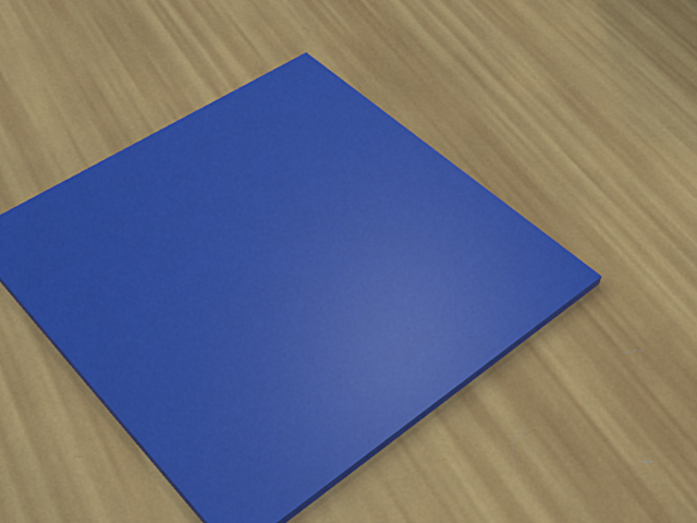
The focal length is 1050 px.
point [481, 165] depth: 270 mm.
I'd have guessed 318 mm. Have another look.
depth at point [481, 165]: 270 mm.
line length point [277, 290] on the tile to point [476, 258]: 47 mm.
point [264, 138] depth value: 270 mm.
